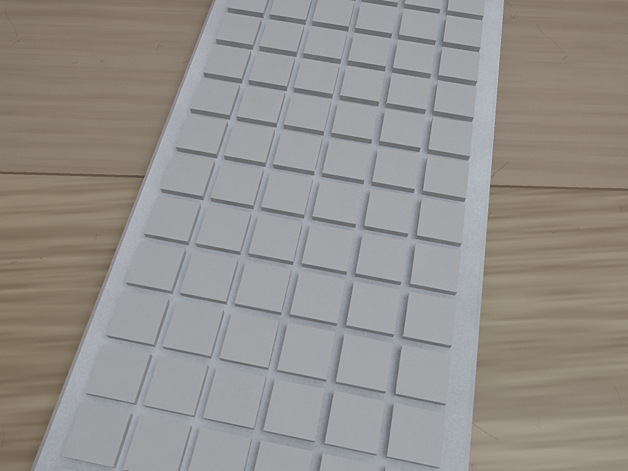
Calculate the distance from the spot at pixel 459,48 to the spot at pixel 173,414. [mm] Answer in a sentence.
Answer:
They're about 187 millimeters apart.
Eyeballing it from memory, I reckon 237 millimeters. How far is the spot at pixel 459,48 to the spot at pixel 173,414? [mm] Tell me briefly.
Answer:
Approximately 187 millimeters.
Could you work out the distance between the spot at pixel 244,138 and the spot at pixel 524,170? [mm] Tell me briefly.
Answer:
roughly 115 millimeters
